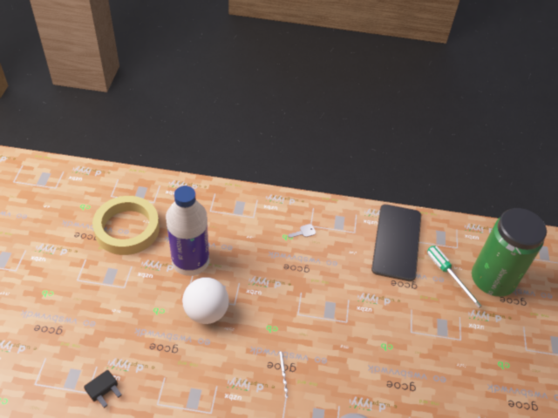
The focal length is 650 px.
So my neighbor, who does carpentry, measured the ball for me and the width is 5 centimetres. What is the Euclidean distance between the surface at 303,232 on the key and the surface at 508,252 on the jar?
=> about 25.6 centimetres
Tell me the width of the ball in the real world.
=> 5 centimetres
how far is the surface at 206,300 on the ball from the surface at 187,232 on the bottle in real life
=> about 7.9 centimetres
